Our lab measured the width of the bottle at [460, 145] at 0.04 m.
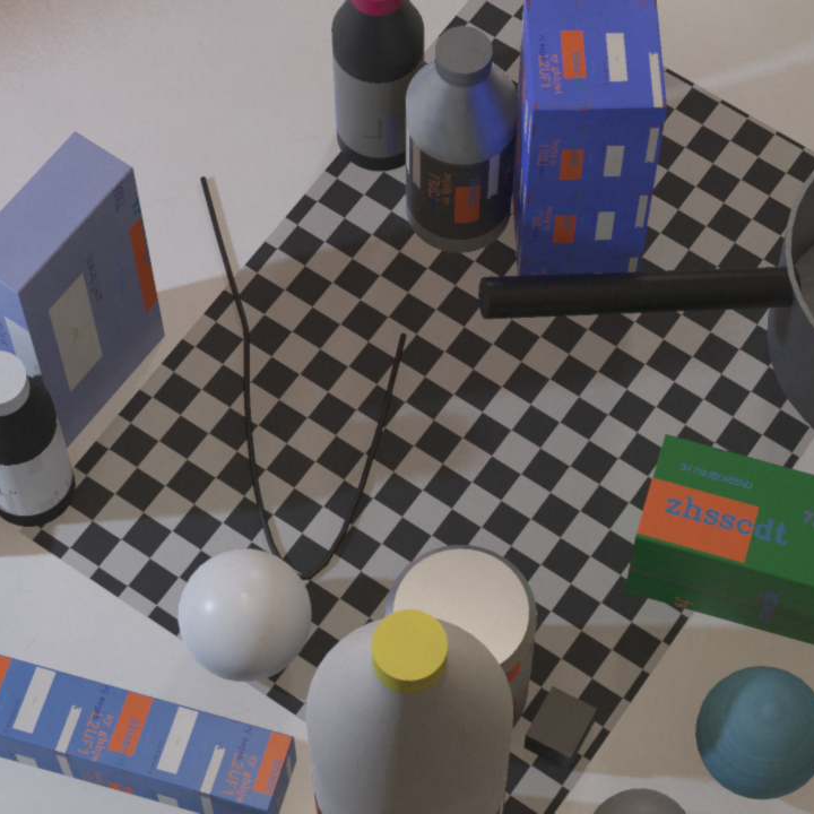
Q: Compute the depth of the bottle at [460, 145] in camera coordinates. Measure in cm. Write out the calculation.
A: Actual span ≈ 4.0 cm (as stated)
Edge pixels: (406, 139), (514, 139)
Span in pixels = 514 − 406 = 108 px
Focal length ≈ 2440 px
Distance from the camera = focal length × actual span ÷ span in pixels = 2440 × 4.0 ÷ 108 = 90.4 cm
